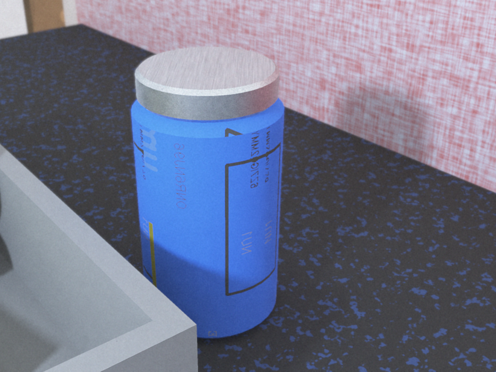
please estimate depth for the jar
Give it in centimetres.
The camera is 29 cm from the jar.
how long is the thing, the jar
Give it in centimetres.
14.7 cm.
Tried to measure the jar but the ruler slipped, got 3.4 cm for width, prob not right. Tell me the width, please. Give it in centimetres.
I'd put it at 7 cm.
